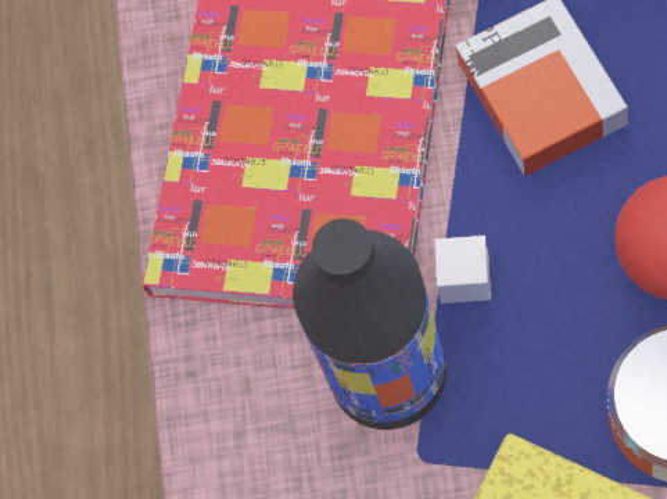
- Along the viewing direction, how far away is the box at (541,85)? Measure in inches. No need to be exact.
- About 47in
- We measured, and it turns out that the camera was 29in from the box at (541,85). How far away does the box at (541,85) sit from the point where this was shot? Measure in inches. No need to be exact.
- 29in
